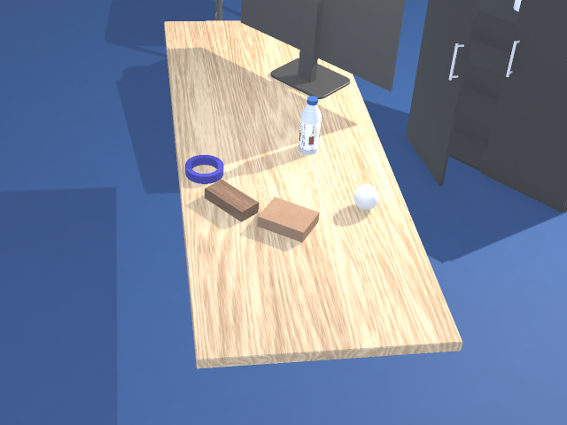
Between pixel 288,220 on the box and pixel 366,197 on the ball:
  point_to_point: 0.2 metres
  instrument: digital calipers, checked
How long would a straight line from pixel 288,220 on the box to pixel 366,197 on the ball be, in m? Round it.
0.2

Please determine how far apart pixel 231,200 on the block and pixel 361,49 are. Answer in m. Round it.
0.6

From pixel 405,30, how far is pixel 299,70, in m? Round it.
2

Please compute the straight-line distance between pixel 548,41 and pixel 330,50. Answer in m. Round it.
0.9

